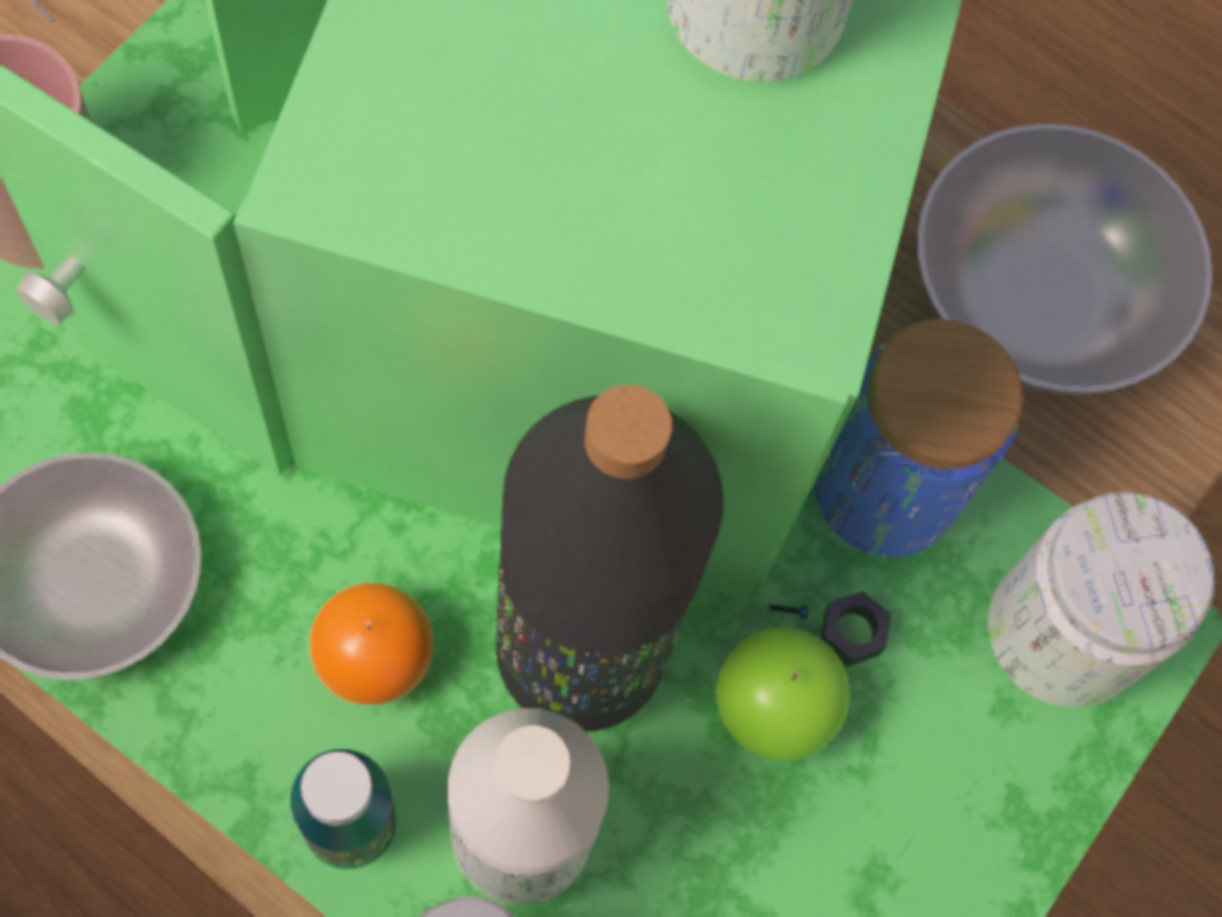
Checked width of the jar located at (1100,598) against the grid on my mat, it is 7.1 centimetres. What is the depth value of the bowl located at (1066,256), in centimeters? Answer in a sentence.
The depth is 93.8 centimetres.
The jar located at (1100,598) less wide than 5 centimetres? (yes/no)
No
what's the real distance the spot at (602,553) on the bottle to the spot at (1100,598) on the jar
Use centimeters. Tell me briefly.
Straight line: 25.2 centimetres.
